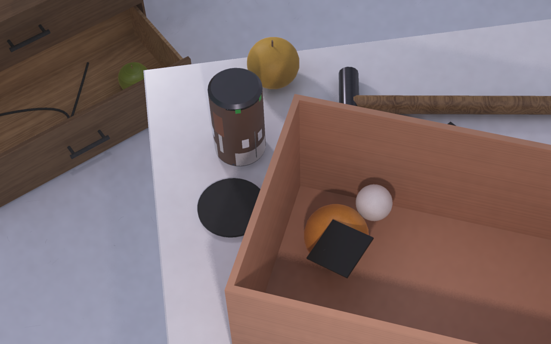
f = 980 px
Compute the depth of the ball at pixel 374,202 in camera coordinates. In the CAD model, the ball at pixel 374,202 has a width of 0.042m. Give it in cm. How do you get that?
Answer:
Real size ≈ 4.2 cm, as given
Opposite edges: (355, 202), (392, 202)
Apparent size = 392 − 355 = 37 px
Depth = focal length × real size / apparent size = 980 × 4.2 / 37 = 111.2 cm
